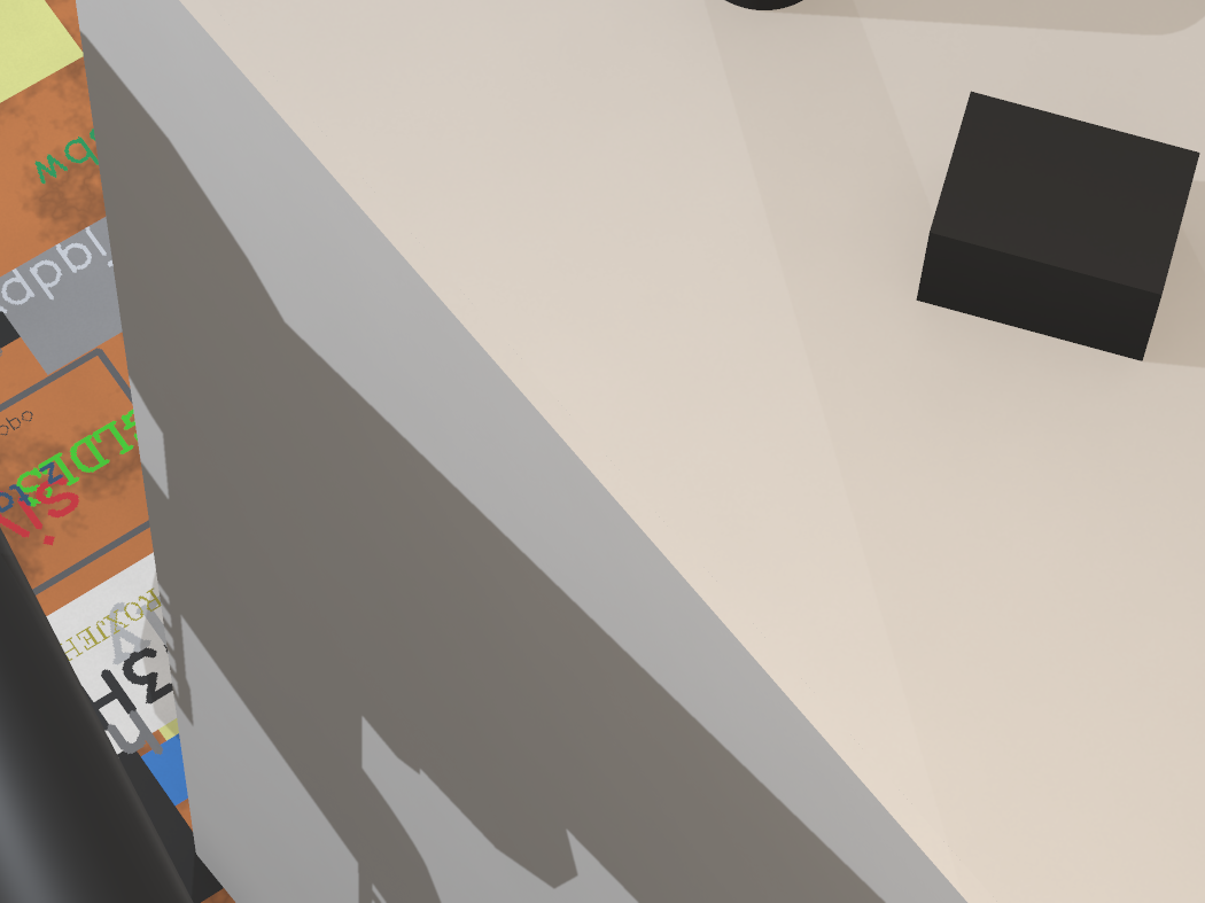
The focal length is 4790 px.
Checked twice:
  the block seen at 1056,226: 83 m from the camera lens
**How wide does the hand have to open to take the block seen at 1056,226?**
About 4.1 cm.

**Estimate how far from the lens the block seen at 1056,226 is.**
It looks closer to 83.3 cm, so I'd double-check that 83 m.

